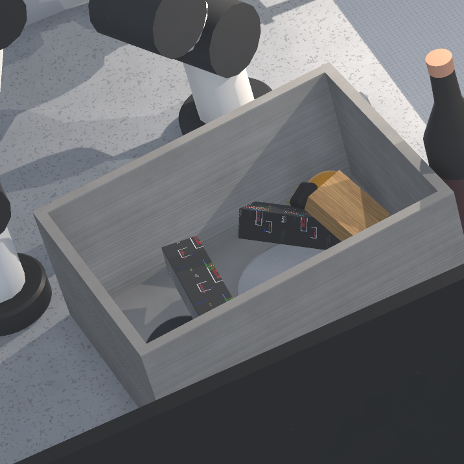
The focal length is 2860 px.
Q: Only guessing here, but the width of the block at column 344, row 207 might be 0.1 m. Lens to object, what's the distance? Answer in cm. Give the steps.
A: Actual size ≈ 7.3 cm
Endpoints: (319, 187), (366, 228)
Size in pixels = √((366 − 319)² + (228 − 187)²) = 62 px
Depth = focal length × actual size ÷ size in pixels = 2860 × 7.3 ÷ 62 = 336.7 cm
